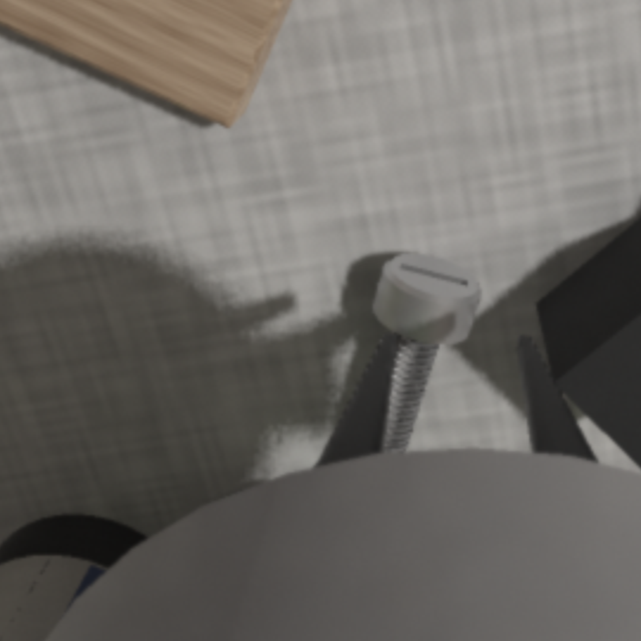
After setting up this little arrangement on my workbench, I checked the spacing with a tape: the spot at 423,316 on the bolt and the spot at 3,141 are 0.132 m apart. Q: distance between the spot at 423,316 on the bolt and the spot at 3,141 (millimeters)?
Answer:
Straight line: 132 mm.
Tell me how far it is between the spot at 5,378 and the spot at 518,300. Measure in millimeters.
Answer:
I get 165 mm.
